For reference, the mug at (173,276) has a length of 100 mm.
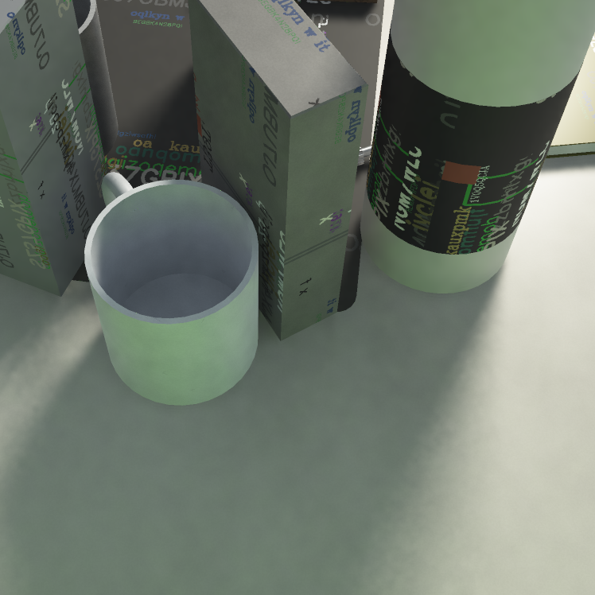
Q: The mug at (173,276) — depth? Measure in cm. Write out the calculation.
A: Physical size = 10.0 cm (from the question)
Endpoints: (171, 180), (171, 404)
Apparent size = 404 - 180 = 224 px
Focal length: about 950 px
Distance from the camera = focal length * physical size / apparent size = 950 * 10.0 / 224 = 42.4 cm
